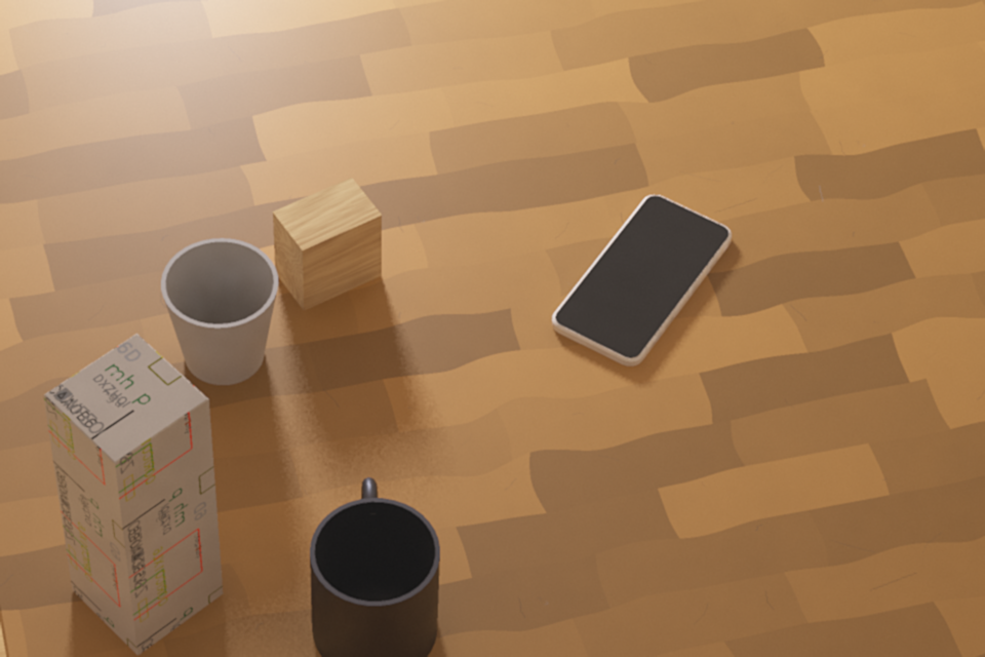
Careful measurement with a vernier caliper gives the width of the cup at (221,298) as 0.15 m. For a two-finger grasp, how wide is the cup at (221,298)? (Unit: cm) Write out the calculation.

Physical size = 15.0 cm, as given
So the width is 15.0 cm.
